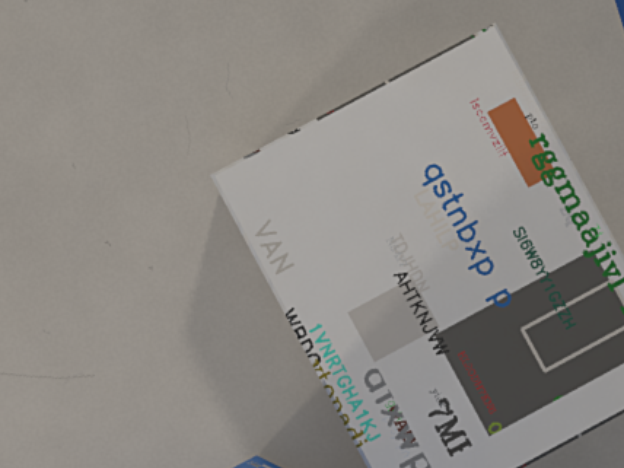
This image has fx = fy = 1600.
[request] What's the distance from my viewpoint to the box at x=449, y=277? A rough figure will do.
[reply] about 35 cm
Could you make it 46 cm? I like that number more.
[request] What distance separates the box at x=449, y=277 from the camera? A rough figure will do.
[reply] about 35 cm
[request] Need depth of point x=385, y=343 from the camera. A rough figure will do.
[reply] about 34 cm
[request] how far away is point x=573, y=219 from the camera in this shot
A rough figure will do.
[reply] about 35 cm
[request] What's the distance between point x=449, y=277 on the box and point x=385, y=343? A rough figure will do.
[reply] about 2 cm
